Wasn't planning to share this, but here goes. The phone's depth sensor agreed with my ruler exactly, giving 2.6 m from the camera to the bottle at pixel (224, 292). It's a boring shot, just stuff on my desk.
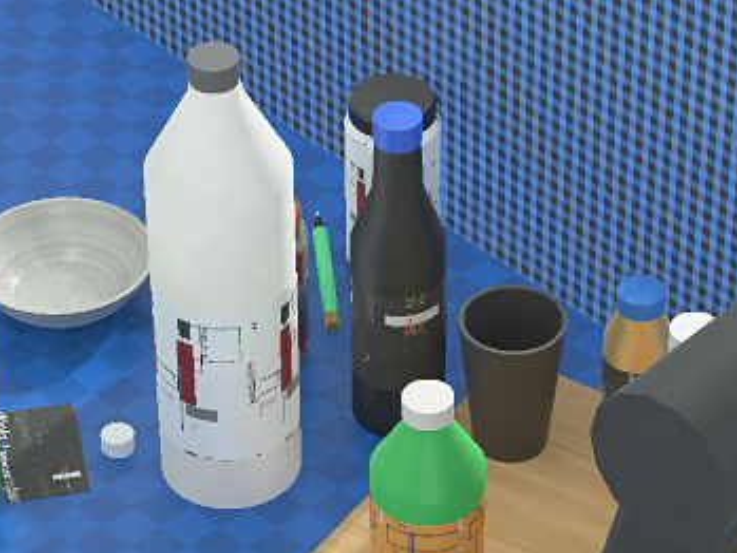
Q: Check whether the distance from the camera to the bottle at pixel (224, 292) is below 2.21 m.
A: No
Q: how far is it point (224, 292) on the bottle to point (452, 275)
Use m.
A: 0.4
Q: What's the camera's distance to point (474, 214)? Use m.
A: 3.63
